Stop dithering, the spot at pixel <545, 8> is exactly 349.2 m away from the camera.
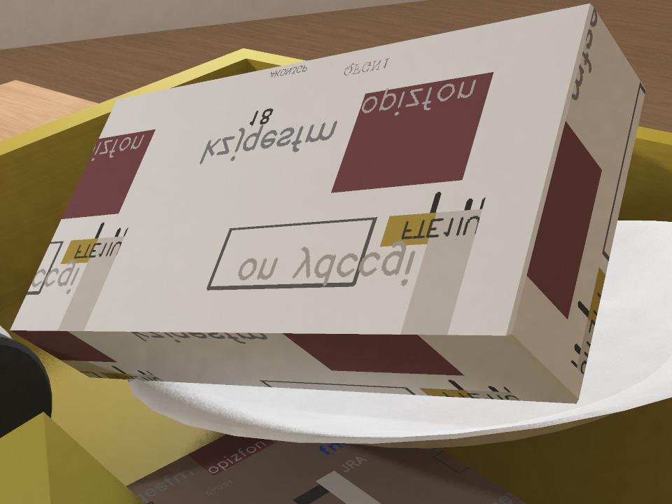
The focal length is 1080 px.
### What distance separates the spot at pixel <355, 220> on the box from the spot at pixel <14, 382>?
roughly 14.3 centimetres

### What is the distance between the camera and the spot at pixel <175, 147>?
roughly 33.9 centimetres

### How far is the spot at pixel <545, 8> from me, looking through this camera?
349.2 m can't be right. It looks like about 349.2 centimetres.

